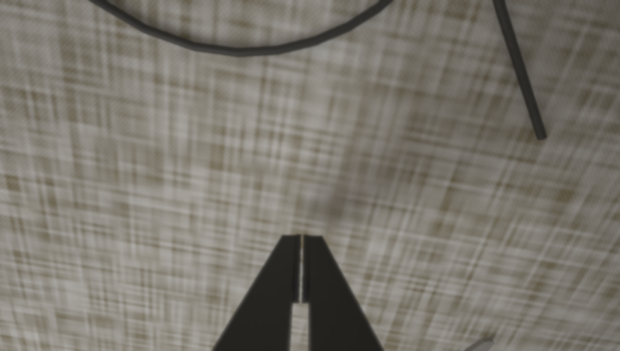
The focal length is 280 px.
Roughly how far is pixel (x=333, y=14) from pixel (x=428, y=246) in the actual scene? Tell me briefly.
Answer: The direct distance between pixel (x=333, y=14) and pixel (x=428, y=246) works out to 110 mm.
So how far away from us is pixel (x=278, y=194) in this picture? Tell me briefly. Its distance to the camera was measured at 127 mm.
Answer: The range from the camera to pixel (x=278, y=194) is 127 mm.
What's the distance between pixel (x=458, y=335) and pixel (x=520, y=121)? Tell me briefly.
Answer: The direct distance between pixel (x=458, y=335) and pixel (x=520, y=121) works out to 116 mm.
